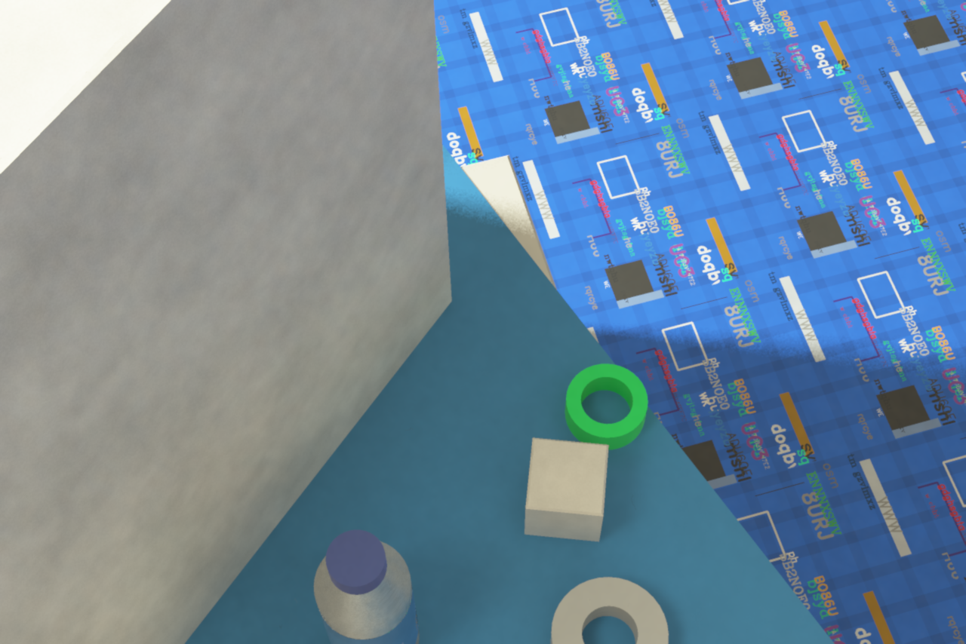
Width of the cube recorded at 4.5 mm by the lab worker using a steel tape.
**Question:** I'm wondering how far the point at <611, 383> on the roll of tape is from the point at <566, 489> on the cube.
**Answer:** 9.7 centimetres

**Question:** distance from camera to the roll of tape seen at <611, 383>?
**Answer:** 94.3 centimetres

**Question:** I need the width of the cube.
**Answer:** Roughly 4.5 centimetres. The 4.5 mm figure must have the wrong number or unit.

